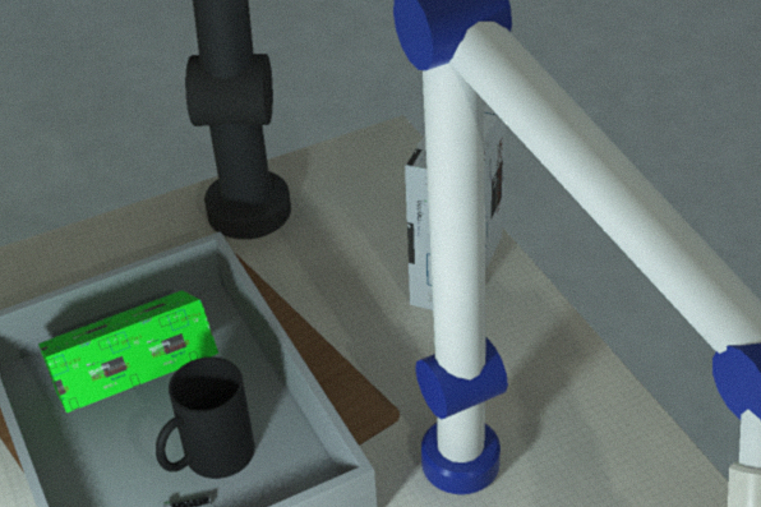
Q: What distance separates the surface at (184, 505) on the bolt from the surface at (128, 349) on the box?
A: About 178 millimeters
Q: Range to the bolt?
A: About 1178 millimeters
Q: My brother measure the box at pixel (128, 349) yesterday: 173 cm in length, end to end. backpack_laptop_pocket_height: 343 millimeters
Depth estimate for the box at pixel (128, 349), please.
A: About 1237 millimeters
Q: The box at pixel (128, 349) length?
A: About 173 millimeters, going by the photo. Is 173 cm a typo?
